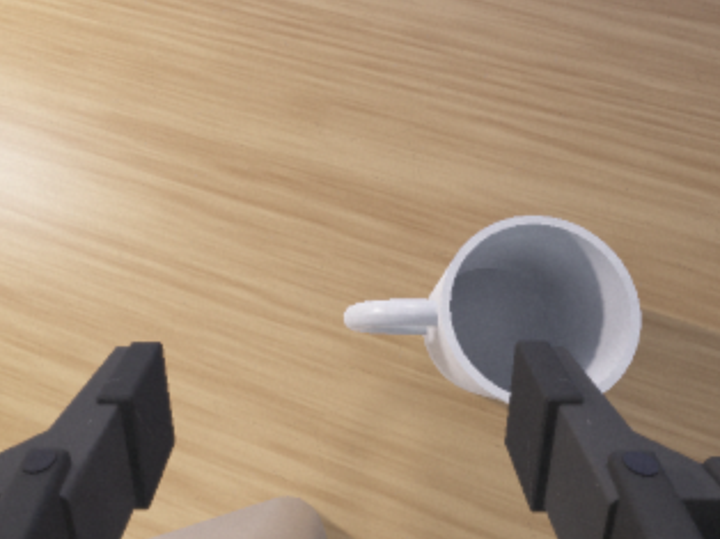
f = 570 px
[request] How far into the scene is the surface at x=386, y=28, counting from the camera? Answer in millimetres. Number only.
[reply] 327
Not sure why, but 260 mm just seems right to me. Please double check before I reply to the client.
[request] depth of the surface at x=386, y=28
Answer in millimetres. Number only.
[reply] 327
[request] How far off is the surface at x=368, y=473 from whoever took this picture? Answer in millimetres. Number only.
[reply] 288
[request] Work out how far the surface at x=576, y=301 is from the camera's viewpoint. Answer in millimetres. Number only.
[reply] 250
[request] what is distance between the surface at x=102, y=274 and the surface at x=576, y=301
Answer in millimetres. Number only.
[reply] 241
